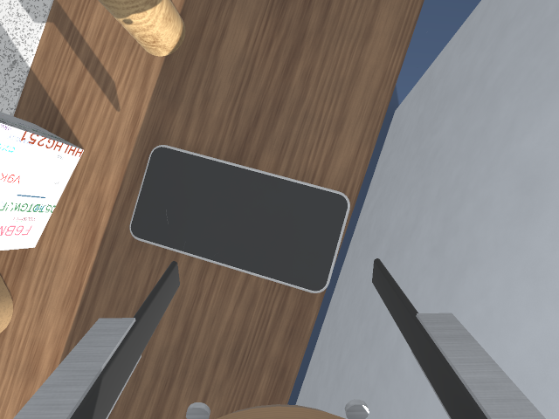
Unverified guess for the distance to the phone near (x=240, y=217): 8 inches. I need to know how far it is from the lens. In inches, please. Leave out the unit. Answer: 9.3
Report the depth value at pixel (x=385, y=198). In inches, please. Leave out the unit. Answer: 32.5
